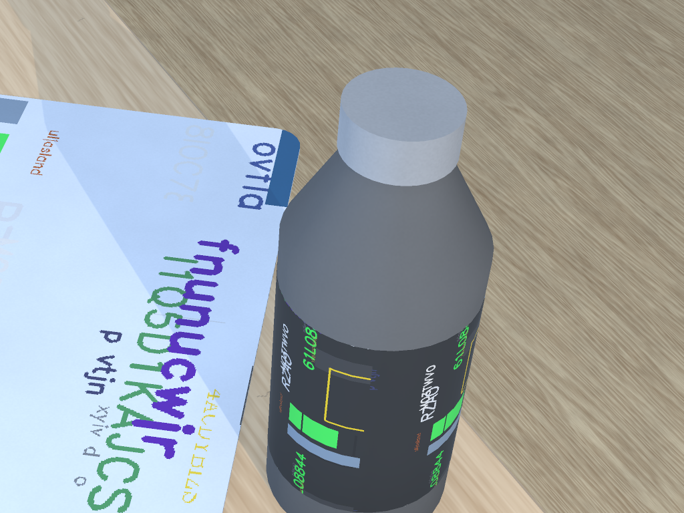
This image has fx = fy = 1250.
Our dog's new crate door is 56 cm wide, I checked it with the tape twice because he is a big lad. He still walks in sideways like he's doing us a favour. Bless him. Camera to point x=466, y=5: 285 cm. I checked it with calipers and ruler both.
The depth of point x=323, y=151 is 240 cm.
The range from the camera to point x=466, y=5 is 285 cm.
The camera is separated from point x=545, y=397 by 198 cm.
